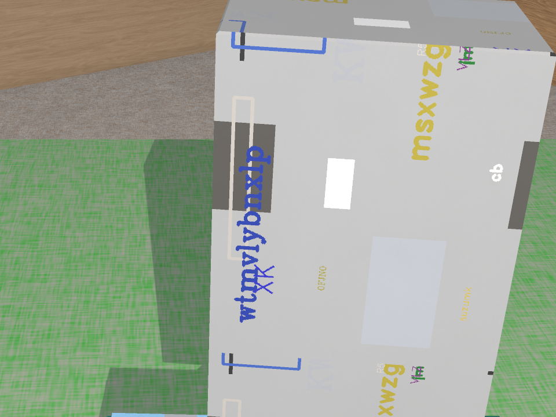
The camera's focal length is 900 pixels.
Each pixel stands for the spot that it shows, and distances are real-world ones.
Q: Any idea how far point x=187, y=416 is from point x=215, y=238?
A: Point x=187, y=416 and point x=215, y=238 are 0.184m apart.
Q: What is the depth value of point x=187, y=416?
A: Relative to the camera, point x=187, y=416 sits at a depth of 0.452m.
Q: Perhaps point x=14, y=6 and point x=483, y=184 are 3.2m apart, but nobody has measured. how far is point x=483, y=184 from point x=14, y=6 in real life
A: Measured in 3D, the distance from point x=14, y=6 to point x=483, y=184 is 3.414m.
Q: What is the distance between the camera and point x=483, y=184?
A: The camera depth at point x=483, y=184 is 0.282m.
